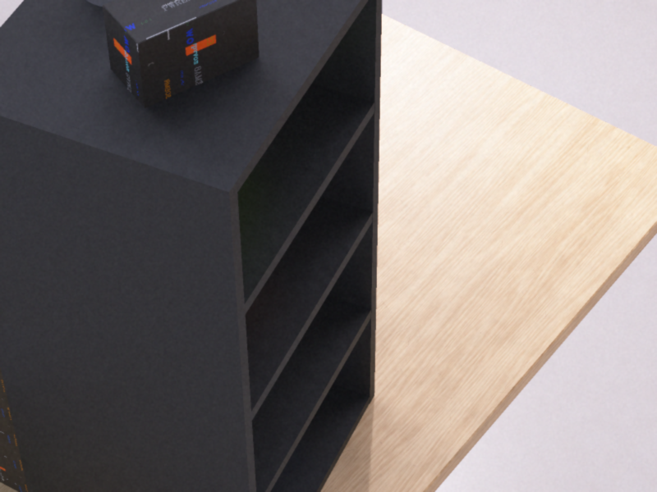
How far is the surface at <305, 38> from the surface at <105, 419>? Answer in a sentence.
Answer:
Between the surface at <305, 38> and the surface at <105, 419>, the distance is 0.5 meters.
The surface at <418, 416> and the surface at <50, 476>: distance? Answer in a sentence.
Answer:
The surface at <418, 416> and the surface at <50, 476> are 0.5 meters apart.
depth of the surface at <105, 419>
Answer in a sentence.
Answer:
The camera sees the surface at <105, 419> at a depth of 2 meters.
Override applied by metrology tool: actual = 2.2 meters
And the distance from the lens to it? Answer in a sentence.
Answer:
The camera is separated from the surface at <105, 419> by 2.2 meters.
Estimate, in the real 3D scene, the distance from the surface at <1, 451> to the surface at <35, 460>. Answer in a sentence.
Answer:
Between the surface at <1, 451> and the surface at <35, 460>, the distance is 0.1 meters.
